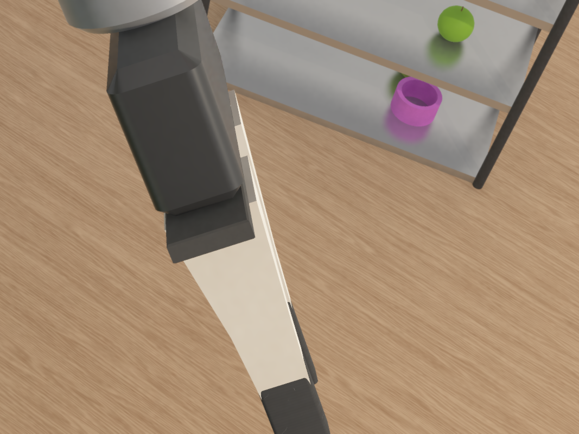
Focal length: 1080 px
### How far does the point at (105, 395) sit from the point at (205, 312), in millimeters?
234

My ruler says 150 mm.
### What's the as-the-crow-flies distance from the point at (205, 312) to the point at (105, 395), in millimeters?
150

